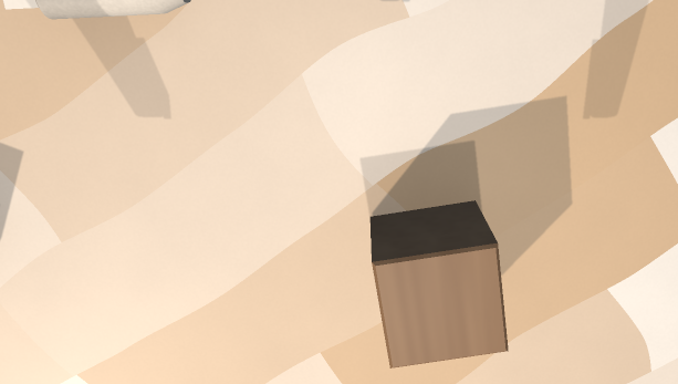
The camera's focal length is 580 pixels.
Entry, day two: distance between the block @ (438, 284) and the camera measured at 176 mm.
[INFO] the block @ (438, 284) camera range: 176 mm.
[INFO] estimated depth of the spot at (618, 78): 190 mm.
